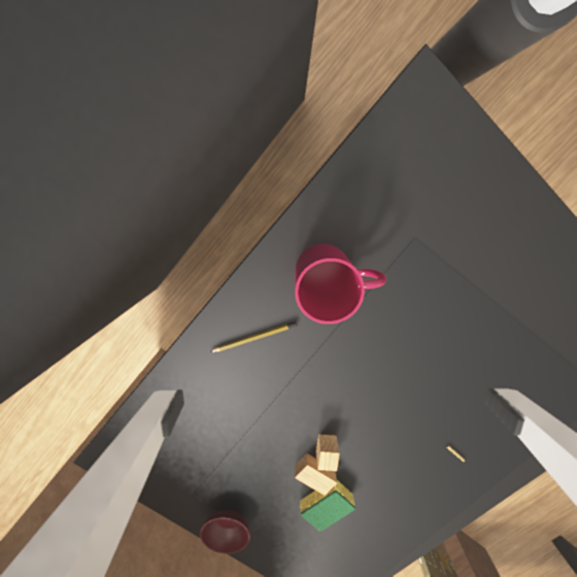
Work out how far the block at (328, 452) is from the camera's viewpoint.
About 51.7 centimetres from the camera.
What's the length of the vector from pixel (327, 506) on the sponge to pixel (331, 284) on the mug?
Close to 40.7 centimetres.
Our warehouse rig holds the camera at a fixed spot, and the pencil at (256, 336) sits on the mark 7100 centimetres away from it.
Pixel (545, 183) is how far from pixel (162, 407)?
I get 54 centimetres.
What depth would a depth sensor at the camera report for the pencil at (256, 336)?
I think there's been a mix-up: it looks like 49.2 centimetres, not 7100 centimetres.
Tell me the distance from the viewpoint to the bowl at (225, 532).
It's 61.9 centimetres away.
